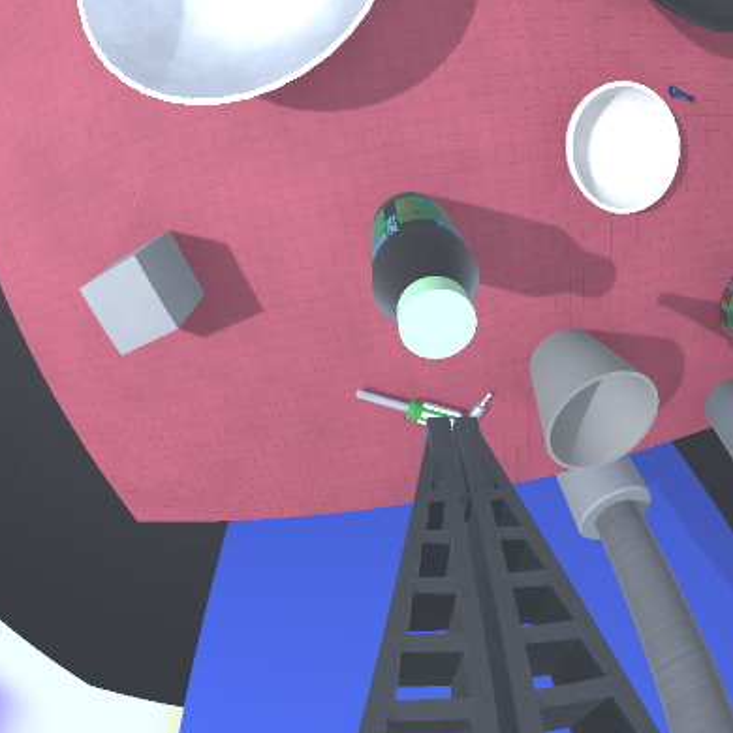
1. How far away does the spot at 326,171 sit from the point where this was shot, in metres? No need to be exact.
0.27
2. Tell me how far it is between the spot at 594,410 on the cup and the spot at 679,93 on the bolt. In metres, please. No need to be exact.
0.25
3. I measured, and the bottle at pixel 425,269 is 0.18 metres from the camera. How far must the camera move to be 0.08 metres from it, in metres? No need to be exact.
0.1
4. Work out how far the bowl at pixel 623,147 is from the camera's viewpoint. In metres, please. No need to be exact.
0.25
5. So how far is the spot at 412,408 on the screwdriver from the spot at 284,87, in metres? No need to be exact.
0.25
